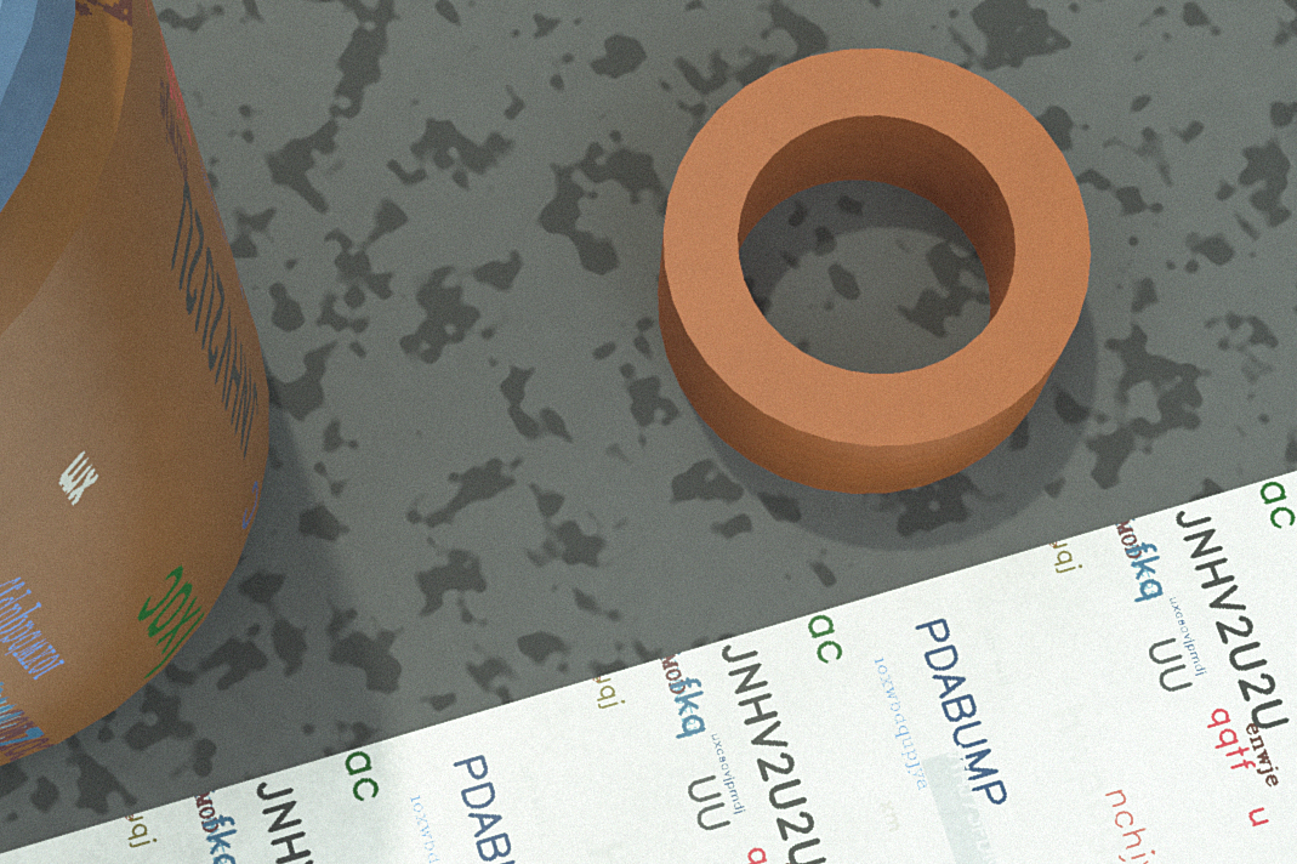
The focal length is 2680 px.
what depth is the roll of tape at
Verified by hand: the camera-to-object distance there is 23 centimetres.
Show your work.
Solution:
Depth = 23.0 cm (from the question)
There's nothing to calculate: the depth is 23.0 cm.
